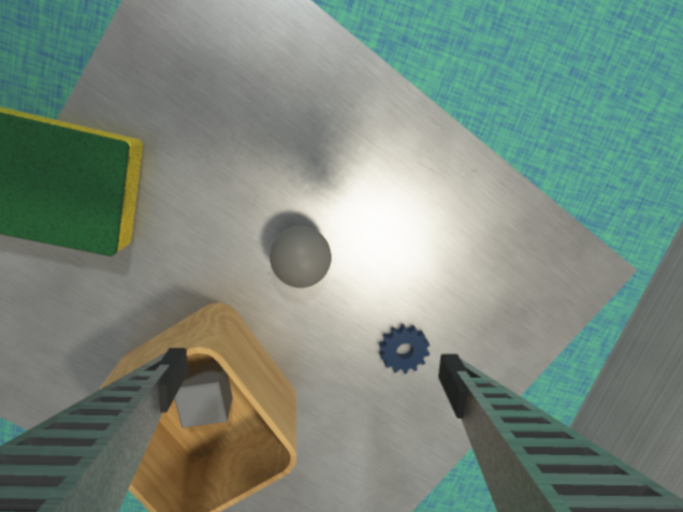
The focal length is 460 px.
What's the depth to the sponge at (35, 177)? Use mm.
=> approximately 252 mm
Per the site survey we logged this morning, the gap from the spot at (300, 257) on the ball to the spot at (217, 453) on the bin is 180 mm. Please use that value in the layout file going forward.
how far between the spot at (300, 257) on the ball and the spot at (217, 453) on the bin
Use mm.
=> 180 mm
